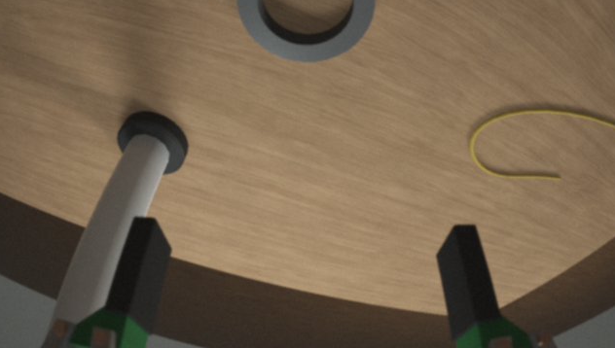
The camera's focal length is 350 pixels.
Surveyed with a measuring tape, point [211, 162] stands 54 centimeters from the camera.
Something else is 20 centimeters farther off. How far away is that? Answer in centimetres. 74 centimeters
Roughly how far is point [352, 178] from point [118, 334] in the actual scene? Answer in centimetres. approx. 46.9 centimeters
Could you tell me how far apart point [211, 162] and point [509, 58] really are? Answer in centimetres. approx. 45.6 centimeters
